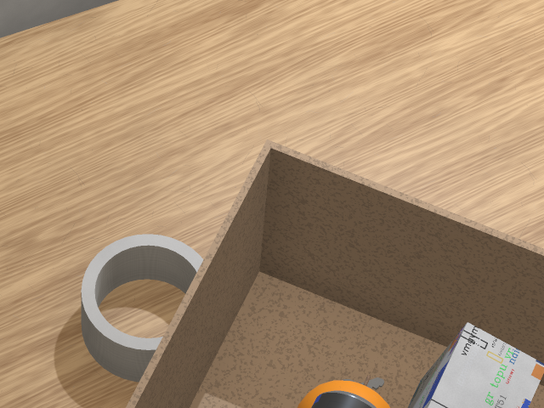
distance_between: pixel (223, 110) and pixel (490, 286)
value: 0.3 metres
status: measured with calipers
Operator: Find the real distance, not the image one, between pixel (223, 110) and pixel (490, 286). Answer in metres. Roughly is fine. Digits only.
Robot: 0.3
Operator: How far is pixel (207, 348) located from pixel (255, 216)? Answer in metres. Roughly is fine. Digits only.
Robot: 0.1
